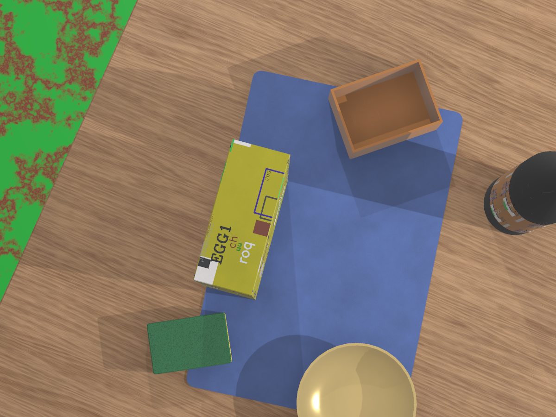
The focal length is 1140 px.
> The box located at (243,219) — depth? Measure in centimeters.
116 cm
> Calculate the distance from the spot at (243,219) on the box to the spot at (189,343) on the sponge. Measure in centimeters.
24.8 cm
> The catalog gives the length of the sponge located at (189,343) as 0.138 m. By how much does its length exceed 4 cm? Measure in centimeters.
9.8 cm
